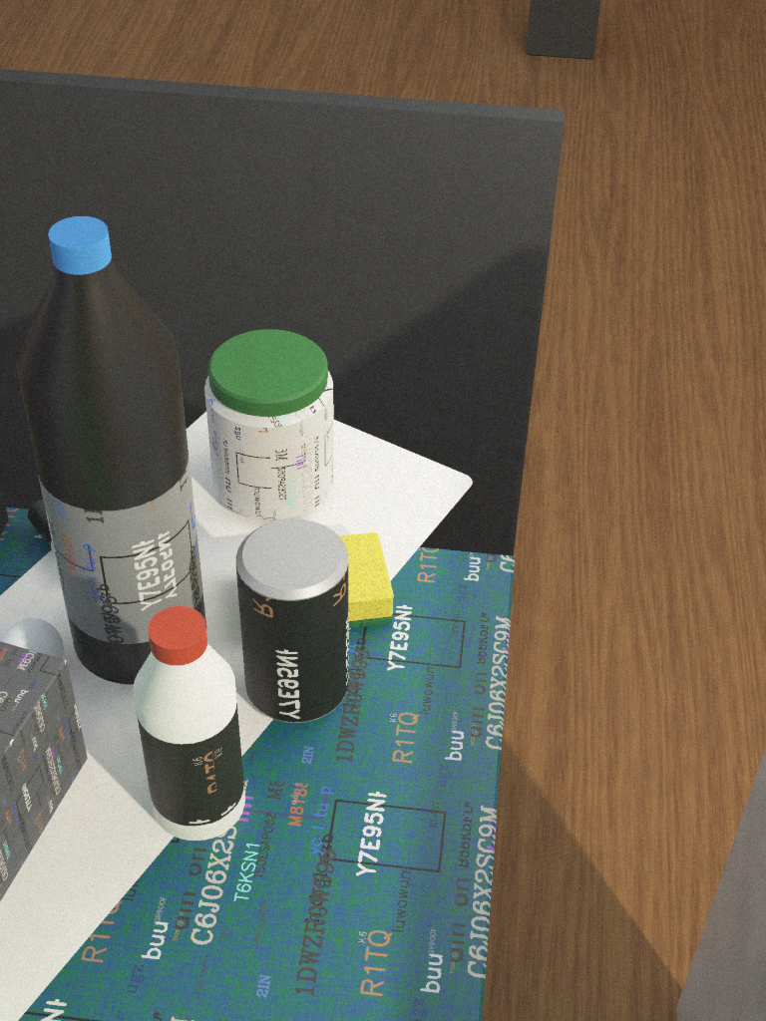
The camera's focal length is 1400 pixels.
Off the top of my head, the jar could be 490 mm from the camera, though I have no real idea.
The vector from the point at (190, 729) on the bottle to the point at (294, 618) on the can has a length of 98 mm.
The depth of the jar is 943 mm.
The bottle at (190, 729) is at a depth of 744 mm.
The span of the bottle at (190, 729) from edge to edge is 54 mm.
